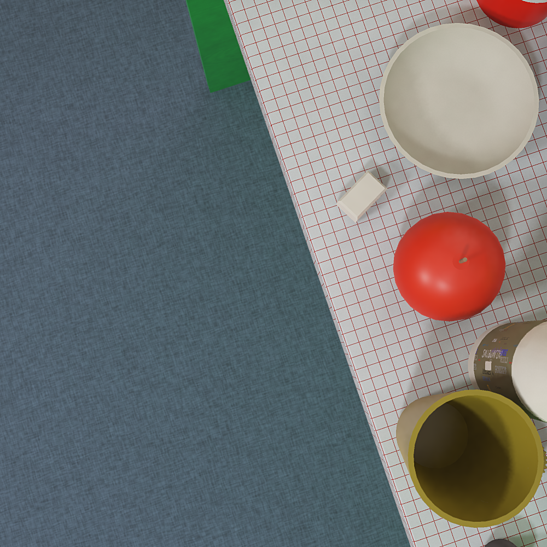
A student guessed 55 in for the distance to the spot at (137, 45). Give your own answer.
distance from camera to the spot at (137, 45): 56 in.
